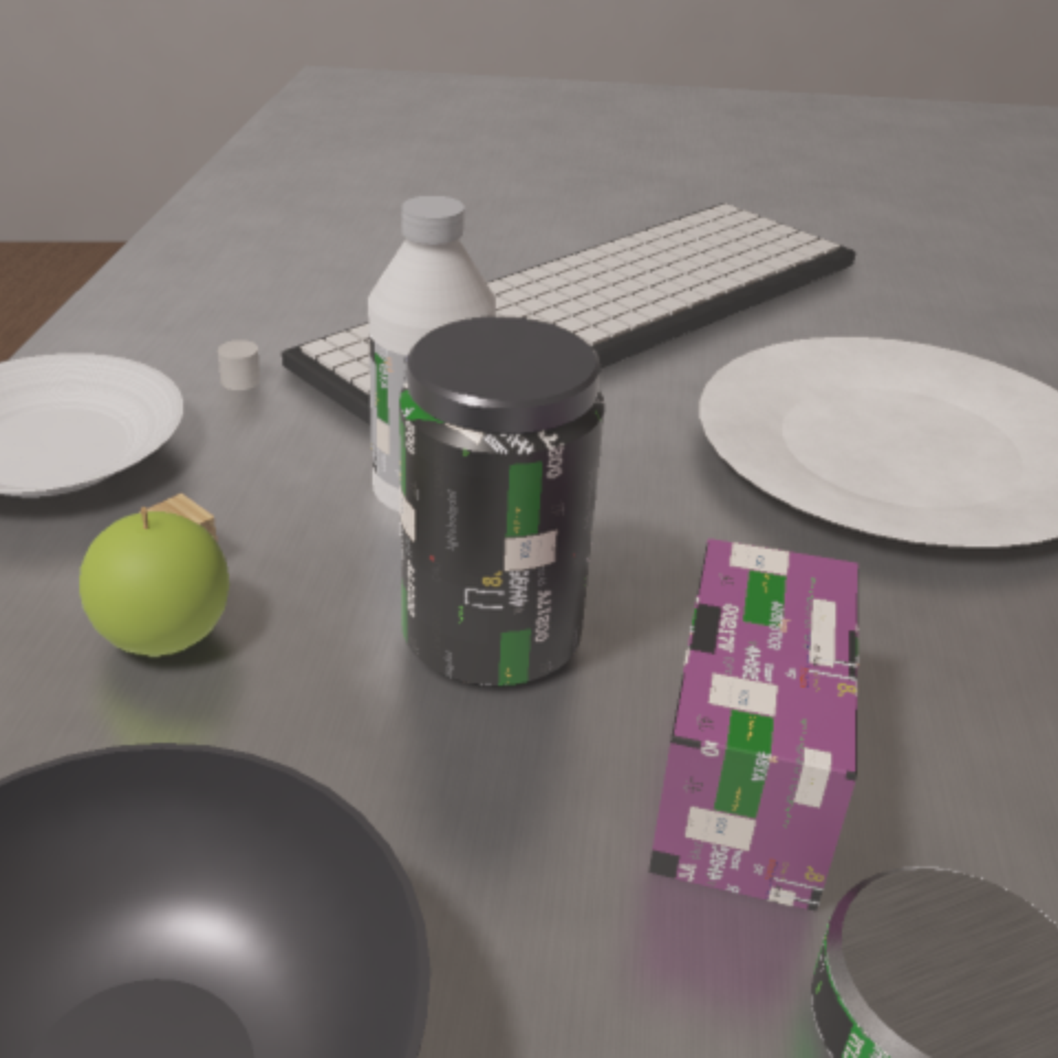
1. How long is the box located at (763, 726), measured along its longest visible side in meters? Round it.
0.14 metres.
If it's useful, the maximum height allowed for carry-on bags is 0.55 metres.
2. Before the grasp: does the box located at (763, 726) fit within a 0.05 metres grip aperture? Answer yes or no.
No.
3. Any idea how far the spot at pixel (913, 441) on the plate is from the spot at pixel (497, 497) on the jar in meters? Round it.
0.35 metres.
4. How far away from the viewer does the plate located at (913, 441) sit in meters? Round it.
0.71 metres.
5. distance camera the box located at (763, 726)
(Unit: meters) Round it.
0.42 metres.
